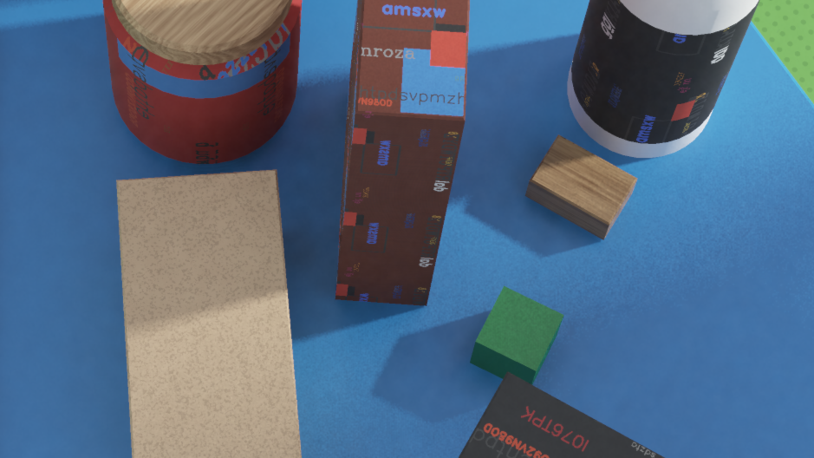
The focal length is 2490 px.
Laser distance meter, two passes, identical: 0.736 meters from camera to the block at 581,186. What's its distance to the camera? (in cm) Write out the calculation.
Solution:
Depth ≈ 73.6 cm (given)
So the depth is 73.6 cm.
